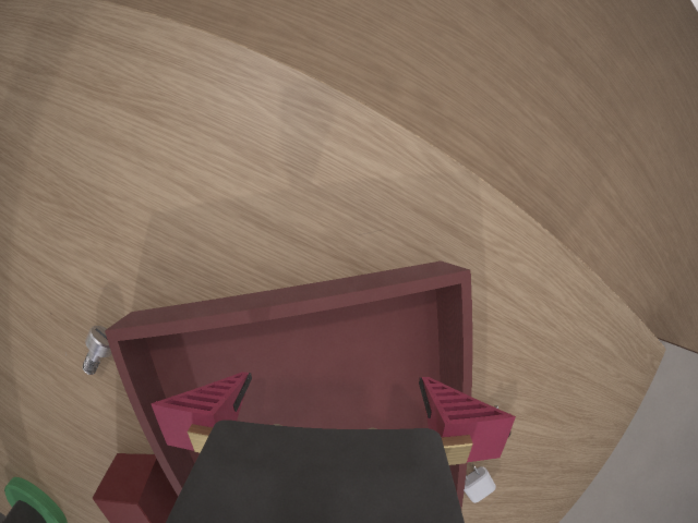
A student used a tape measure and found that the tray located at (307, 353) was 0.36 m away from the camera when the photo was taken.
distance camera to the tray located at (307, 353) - 0.36 m
